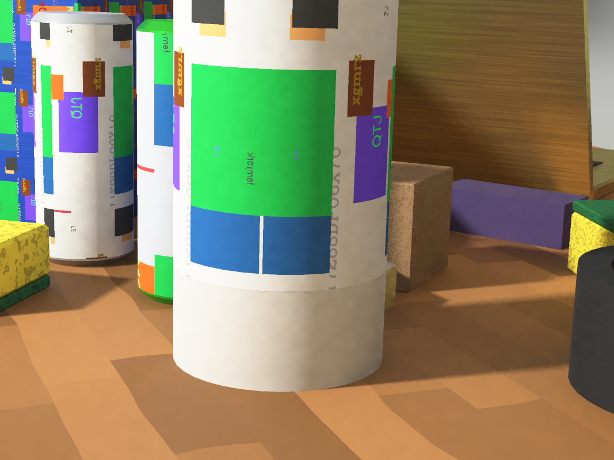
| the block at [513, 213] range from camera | 68.2 centimetres |
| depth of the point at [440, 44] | 80.5 centimetres |
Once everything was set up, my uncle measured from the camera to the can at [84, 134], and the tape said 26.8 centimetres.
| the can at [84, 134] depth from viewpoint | 26.8 centimetres |
